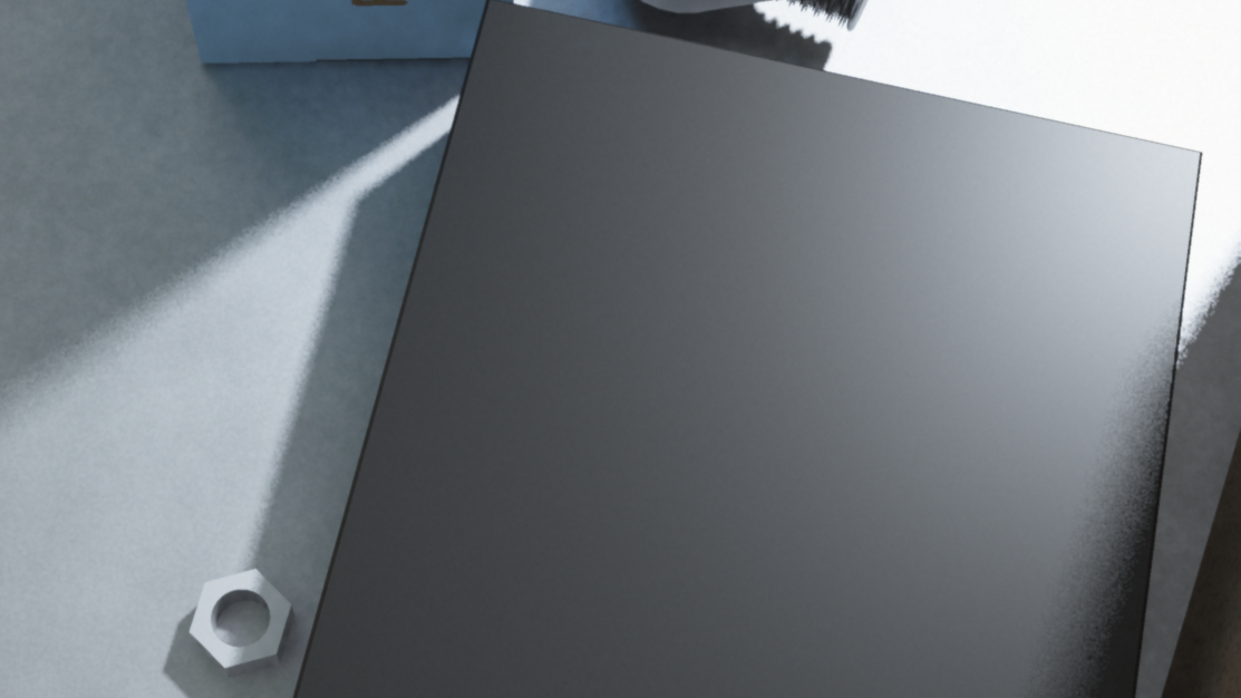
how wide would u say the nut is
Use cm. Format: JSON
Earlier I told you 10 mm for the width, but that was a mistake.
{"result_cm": 2}
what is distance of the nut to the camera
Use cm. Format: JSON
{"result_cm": 38.3}
